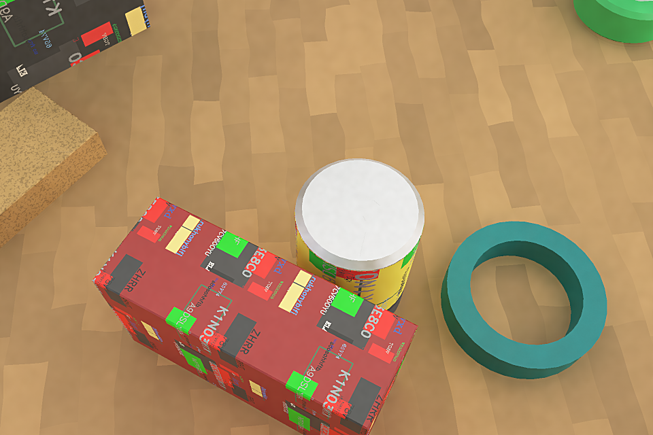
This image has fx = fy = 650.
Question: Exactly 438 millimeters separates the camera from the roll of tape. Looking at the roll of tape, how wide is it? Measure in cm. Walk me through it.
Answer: Depth = 43.8 cm (your figure)
Edges: (463, 241), (580, 357)
Span in pixels = √((580 - 463)² + (357 - 241)²) = 165 px
Actual span = depth · span in pixels / focal length = 43.8 · 165 / 650 = 11.1 cm
